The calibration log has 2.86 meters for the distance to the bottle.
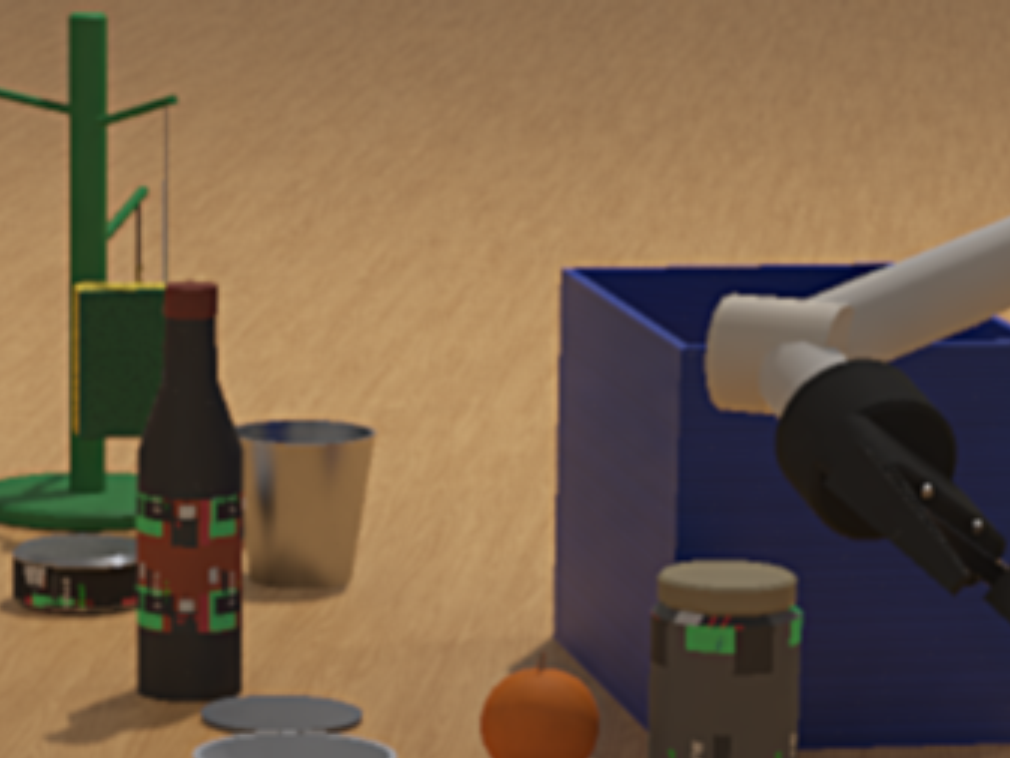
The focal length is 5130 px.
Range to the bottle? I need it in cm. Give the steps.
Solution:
Distance ~ 286.0 cm, as given
No estimate is needed, so the answer is 286.0 cm.
